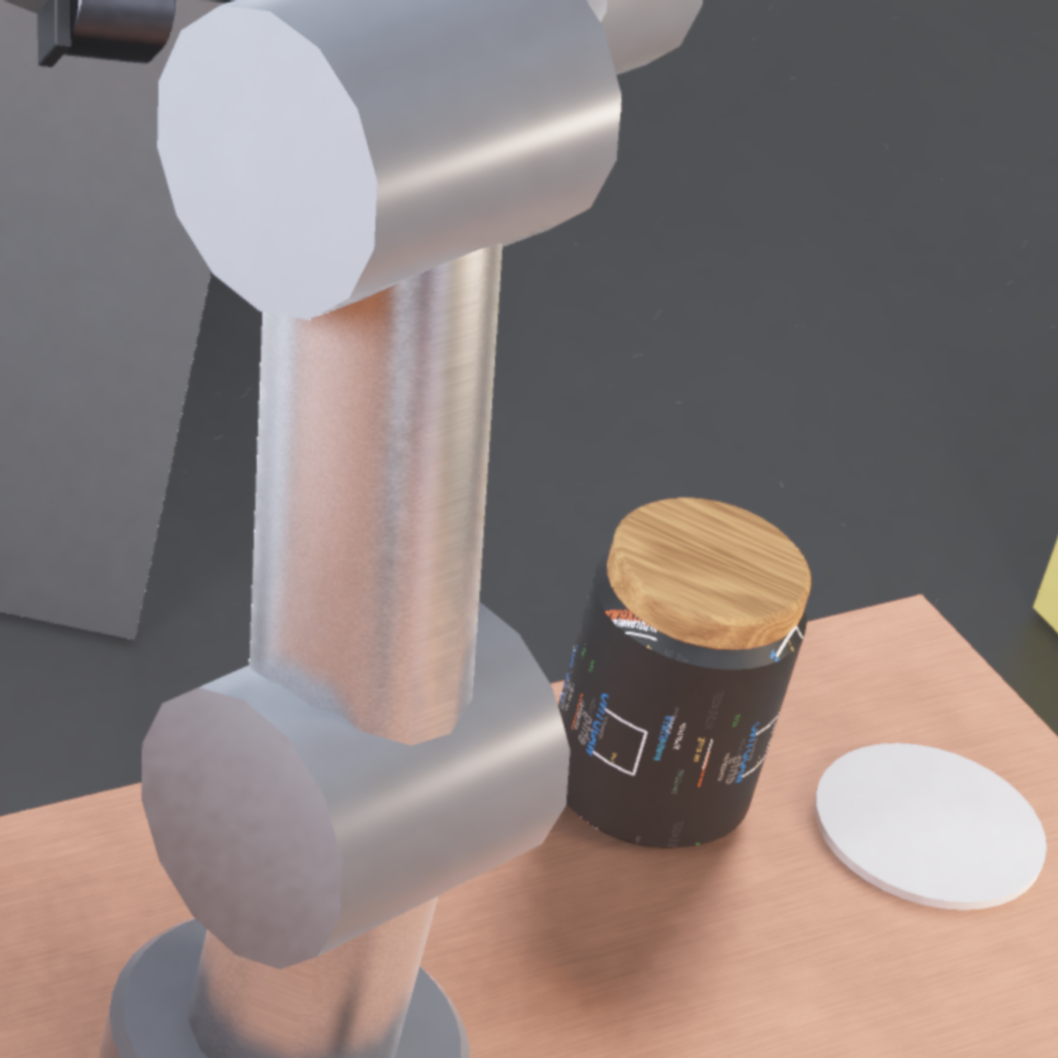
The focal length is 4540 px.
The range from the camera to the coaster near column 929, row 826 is 1.75 m.
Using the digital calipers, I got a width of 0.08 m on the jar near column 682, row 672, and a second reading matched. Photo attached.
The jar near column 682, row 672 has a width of 0.08 m.
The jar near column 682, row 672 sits 1.66 m from the camera.
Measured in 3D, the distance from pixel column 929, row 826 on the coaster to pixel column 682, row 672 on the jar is 0.15 m.
